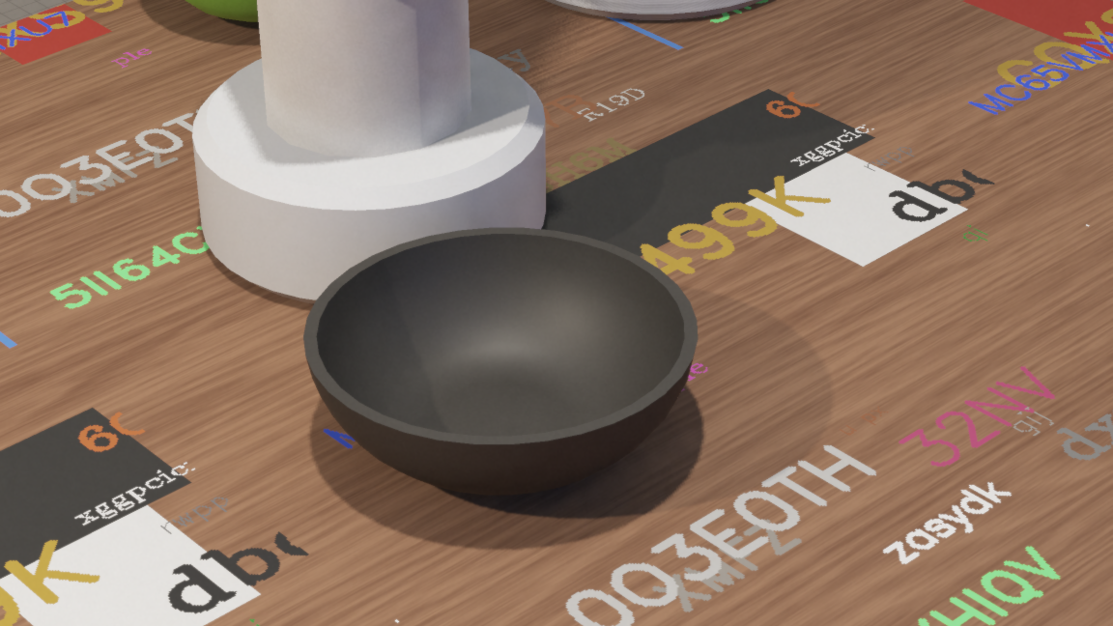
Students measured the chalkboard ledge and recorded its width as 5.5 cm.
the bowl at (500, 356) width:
8.5 cm
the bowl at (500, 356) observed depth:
56.9 cm
